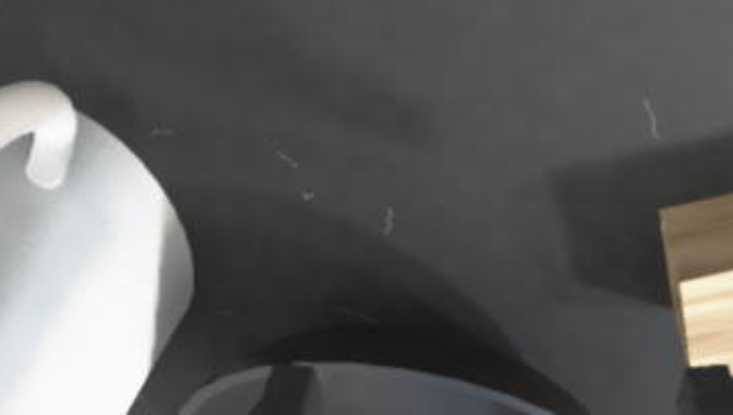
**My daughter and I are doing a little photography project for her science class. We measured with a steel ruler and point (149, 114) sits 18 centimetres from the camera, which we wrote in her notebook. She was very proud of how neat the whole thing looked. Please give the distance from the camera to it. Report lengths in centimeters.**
18 centimetres

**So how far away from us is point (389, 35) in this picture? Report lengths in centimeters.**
15 centimetres

